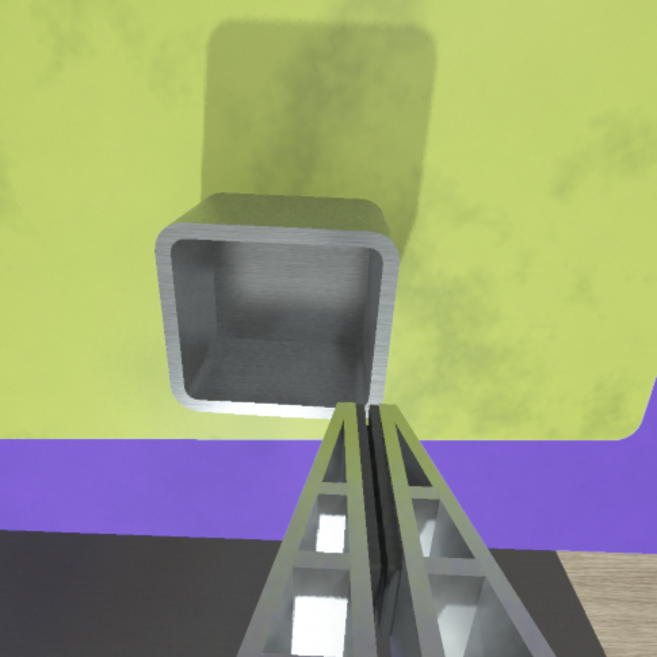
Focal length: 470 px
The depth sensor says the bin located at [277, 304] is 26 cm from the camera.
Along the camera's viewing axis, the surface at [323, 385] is 22.9 cm out.
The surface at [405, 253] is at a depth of 24.9 cm.
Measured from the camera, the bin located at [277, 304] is 26 cm away.
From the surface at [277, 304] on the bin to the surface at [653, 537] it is 31.1 cm.
